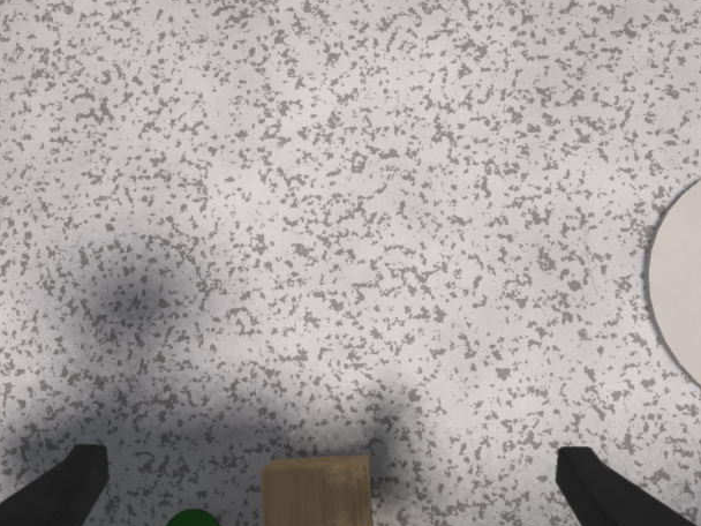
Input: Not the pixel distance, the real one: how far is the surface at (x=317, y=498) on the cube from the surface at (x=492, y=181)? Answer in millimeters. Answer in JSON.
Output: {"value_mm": 129}
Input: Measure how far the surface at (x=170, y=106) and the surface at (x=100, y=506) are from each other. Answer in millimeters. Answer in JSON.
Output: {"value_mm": 151}
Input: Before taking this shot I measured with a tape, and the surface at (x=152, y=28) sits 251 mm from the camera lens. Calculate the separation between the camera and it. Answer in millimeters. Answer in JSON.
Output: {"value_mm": 251}
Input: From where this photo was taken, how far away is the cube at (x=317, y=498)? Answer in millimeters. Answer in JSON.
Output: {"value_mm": 189}
